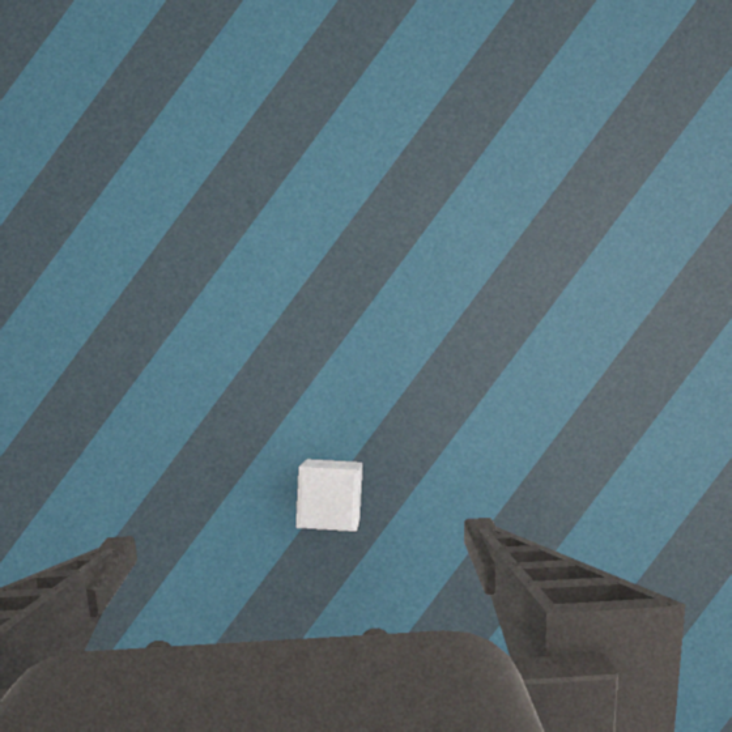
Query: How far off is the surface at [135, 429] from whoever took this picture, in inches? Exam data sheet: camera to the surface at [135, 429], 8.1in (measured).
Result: You said it's 8.1in.
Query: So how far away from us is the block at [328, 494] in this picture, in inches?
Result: That's 7.2in.
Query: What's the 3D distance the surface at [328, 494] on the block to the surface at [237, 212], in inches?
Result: It comes to 4.2in.
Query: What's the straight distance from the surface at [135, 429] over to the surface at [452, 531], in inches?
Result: Straight line: 4.7in.
